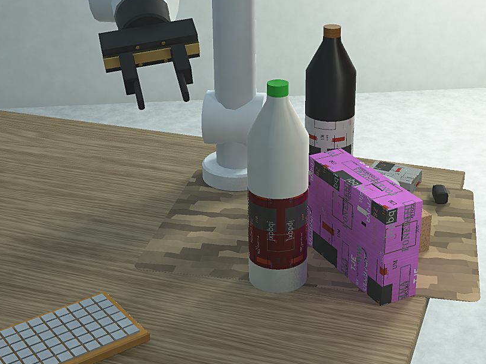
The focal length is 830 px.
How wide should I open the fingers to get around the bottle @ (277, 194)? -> 8.5 cm
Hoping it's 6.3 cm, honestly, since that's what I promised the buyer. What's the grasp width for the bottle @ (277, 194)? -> 8.5 cm
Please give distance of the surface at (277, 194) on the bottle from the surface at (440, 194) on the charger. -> 43 cm
